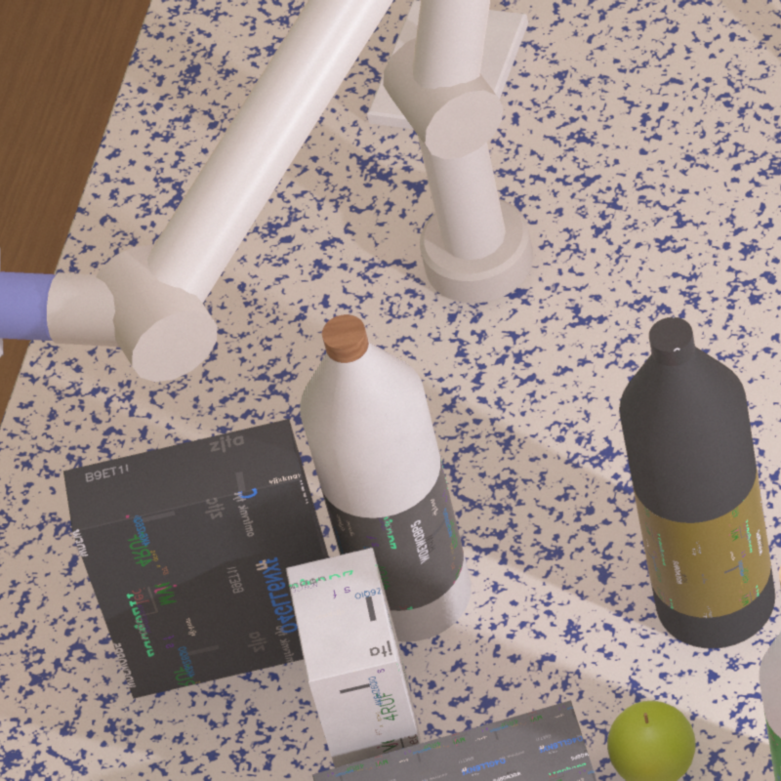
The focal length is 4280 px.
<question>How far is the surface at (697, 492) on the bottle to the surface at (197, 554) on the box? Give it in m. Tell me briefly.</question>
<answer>About 0.36 metres, straight-line.</answer>
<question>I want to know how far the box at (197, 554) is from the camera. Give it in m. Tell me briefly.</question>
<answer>Roughly 3.02 metres.</answer>
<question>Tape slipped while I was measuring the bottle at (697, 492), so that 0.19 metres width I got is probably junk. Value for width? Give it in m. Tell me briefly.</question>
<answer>Maybe 0.09 metres.</answer>
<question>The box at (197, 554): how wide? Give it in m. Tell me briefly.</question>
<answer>Approximately 0.17 metres.</answer>
